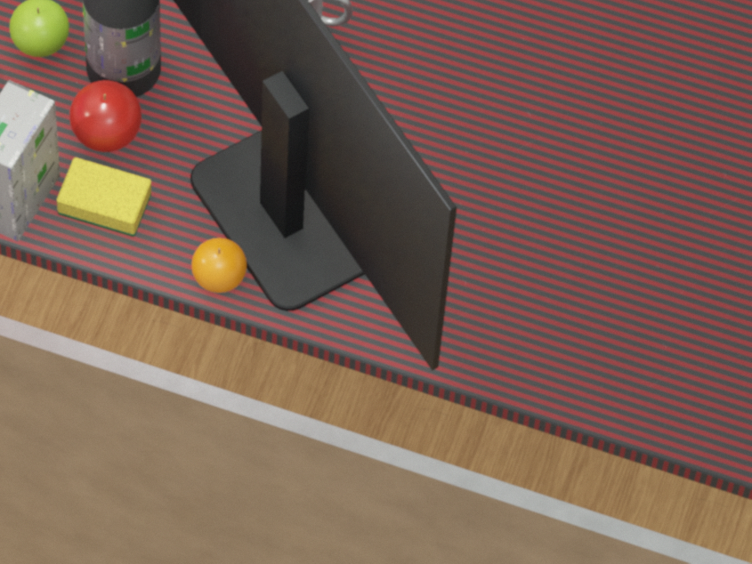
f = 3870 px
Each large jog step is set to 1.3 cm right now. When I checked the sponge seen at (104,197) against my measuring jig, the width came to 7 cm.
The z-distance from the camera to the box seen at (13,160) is 435 cm.
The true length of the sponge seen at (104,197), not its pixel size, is 10 cm.
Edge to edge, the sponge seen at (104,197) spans 7 cm.
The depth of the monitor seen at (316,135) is 428 cm.
